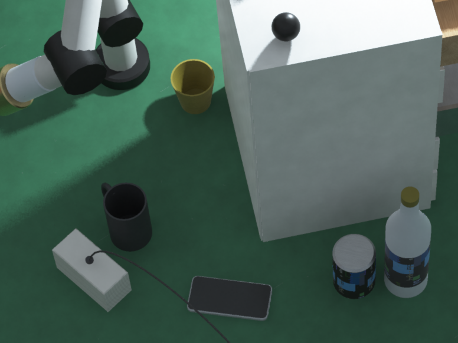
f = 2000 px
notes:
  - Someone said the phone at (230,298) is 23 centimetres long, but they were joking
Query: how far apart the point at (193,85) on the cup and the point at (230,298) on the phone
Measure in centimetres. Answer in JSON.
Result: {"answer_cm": 44}
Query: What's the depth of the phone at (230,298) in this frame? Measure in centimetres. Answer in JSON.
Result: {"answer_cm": 346}
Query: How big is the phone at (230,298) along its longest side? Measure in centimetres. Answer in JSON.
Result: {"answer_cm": 14}
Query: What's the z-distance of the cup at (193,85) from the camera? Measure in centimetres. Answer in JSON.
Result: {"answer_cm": 369}
